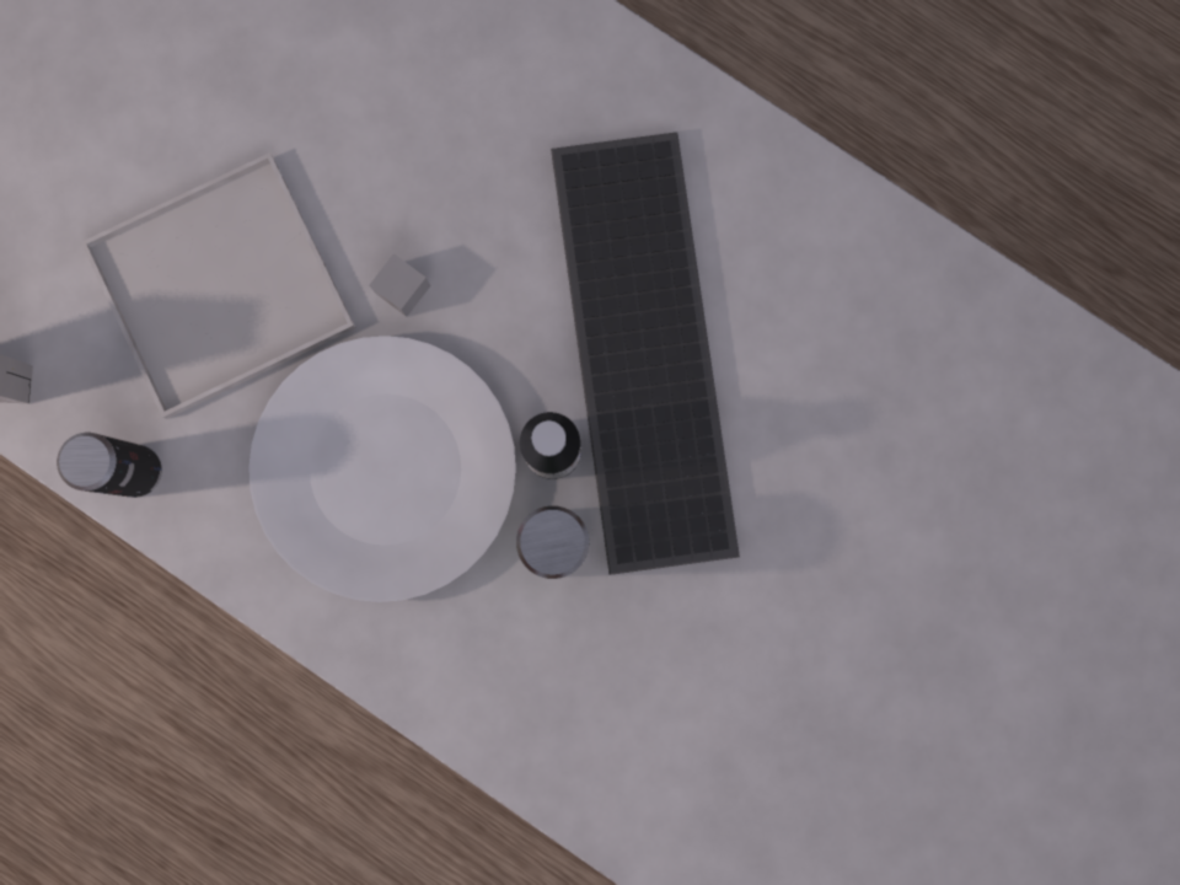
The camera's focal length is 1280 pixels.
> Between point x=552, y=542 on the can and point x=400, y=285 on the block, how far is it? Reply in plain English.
Around 0.306 meters.
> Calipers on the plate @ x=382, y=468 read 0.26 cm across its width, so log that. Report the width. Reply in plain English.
It looks closer to 0.26 meters, so I'd double-check that 0.26 cm.
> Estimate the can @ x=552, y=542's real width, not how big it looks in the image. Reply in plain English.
It's about 0.064 meters across.
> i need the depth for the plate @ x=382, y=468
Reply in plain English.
Somewhere near 1.272 meters.
